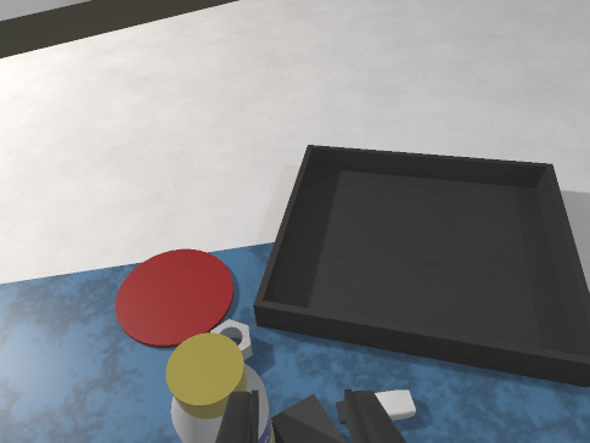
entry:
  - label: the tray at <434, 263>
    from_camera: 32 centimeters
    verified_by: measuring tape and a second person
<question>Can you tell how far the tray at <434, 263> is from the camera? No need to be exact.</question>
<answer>No need to estimate: it's 32 centimeters.</answer>
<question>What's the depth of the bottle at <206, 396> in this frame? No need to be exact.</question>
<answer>It's 14 centimeters away.</answer>
